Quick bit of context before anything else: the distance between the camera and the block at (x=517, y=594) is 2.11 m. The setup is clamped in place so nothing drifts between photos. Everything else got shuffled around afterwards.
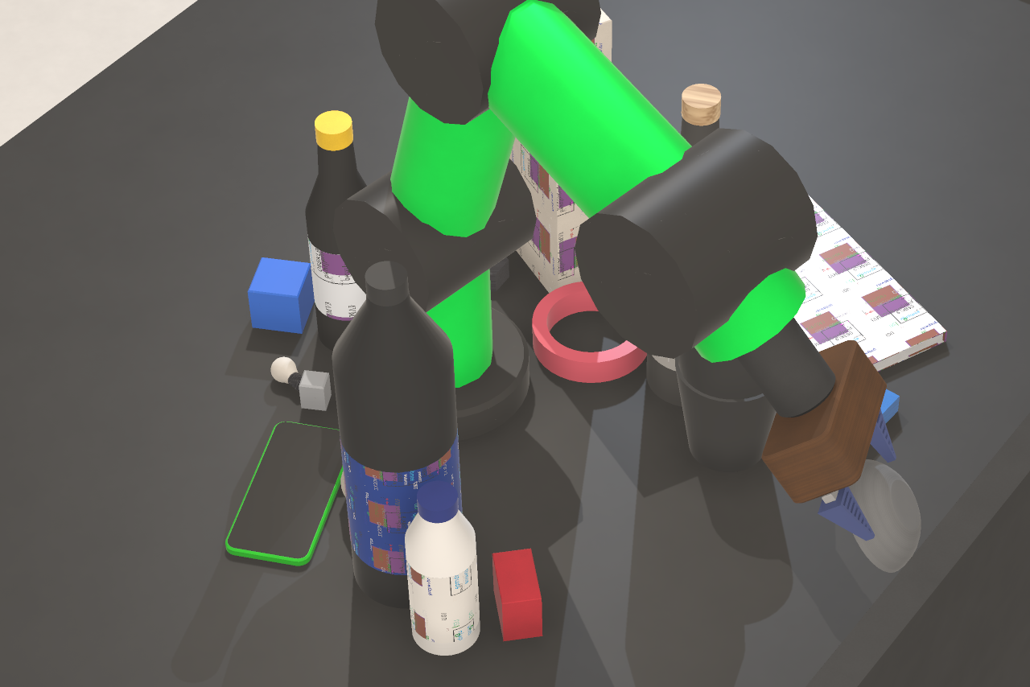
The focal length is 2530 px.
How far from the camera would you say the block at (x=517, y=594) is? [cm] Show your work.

Depth ≈ 211.0 cm (as stated)
No estimate is needed, so the answer is 211.0 cm.
